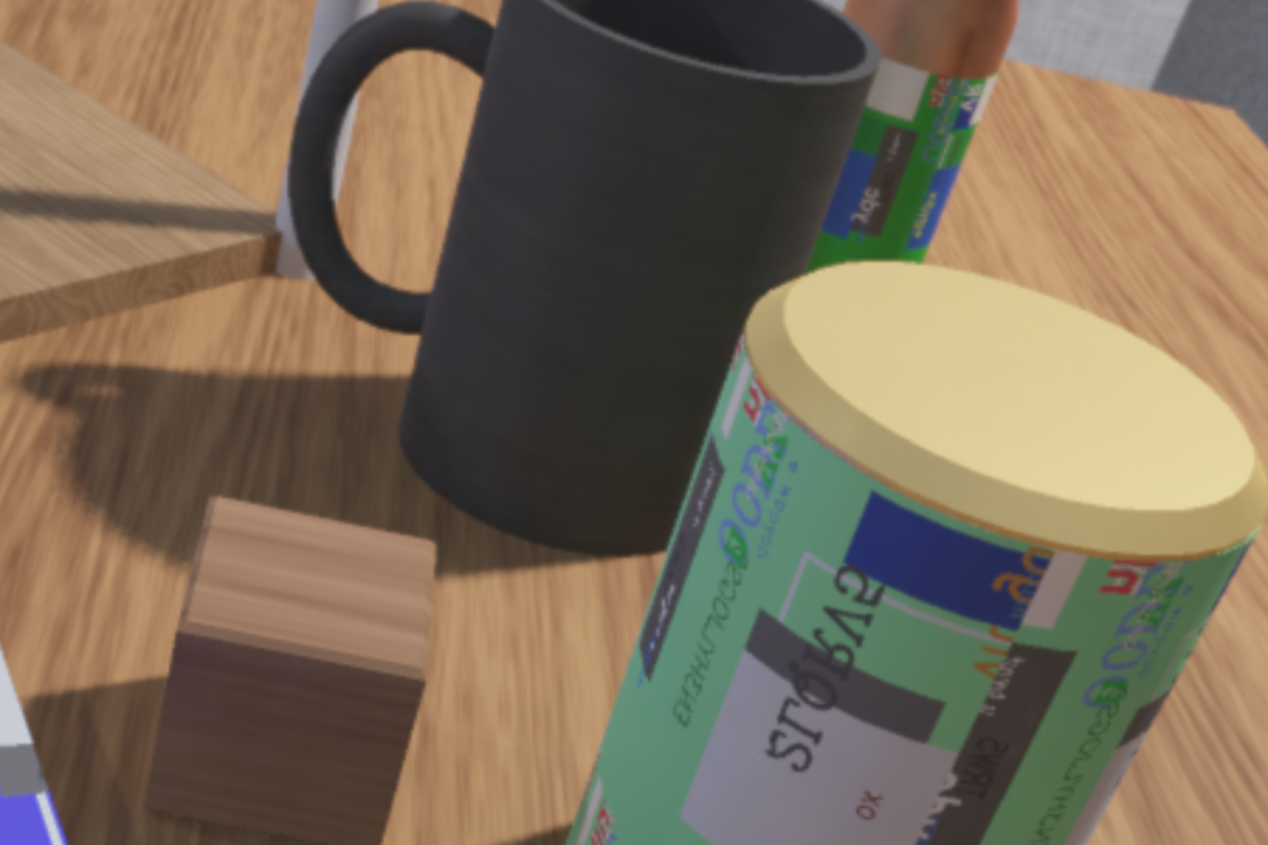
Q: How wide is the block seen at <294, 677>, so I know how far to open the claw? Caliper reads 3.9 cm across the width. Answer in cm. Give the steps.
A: Physical size ≈ 3.9 cm, as given
No estimate is needed, so the answer is 3.9 cm.
